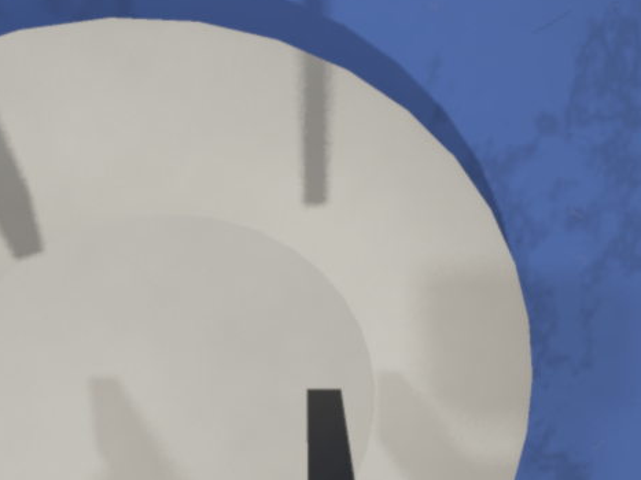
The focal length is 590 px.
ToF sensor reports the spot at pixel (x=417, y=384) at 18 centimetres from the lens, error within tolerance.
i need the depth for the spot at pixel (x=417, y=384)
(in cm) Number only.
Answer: 18
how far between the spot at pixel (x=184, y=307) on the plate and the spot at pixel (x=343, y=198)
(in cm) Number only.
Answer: 5.2
